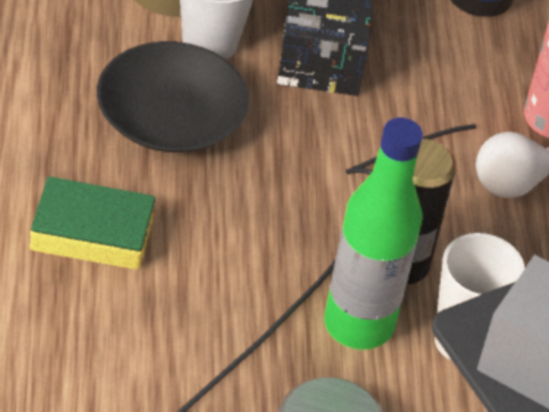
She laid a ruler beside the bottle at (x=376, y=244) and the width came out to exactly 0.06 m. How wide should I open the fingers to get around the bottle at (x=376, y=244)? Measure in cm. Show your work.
Actual size = 6.0 cm, as given
No estimate is needed, so the answer is 6.0 cm.
